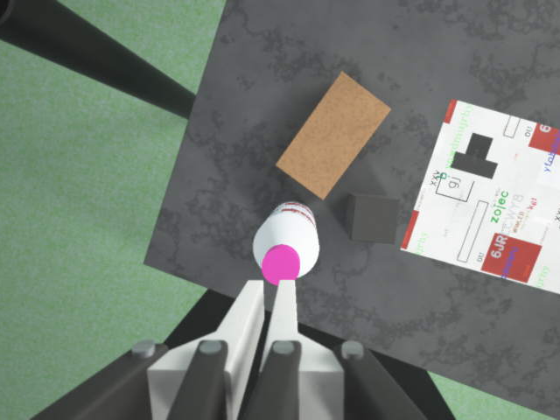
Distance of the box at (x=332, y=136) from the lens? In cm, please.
34.8
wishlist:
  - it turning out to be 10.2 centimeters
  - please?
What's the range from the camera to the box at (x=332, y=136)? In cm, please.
34.8
